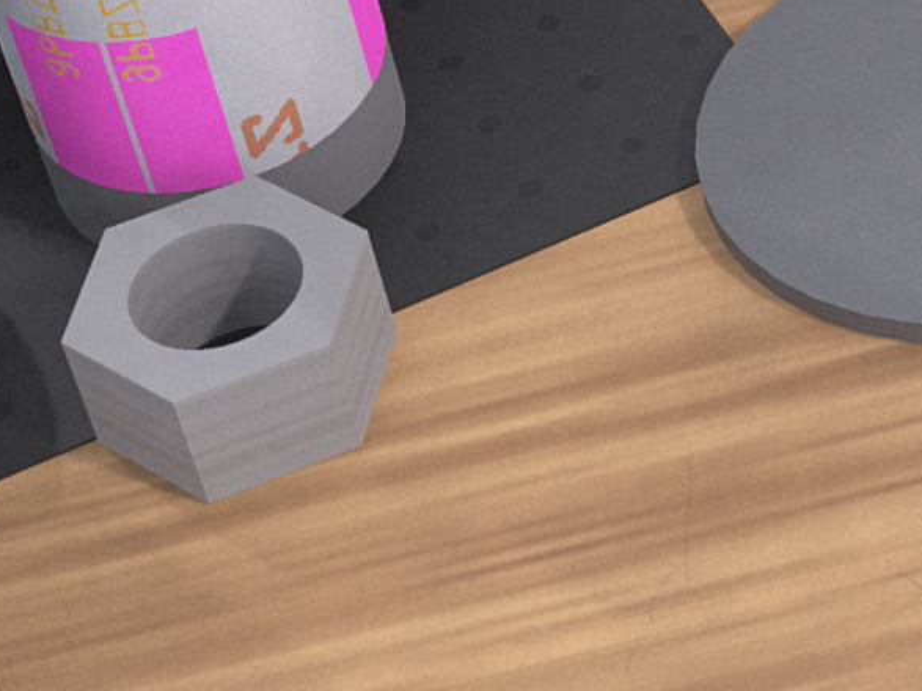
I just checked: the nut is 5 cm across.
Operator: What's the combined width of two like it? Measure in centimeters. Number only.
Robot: 10
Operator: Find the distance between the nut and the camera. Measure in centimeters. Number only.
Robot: 66.6
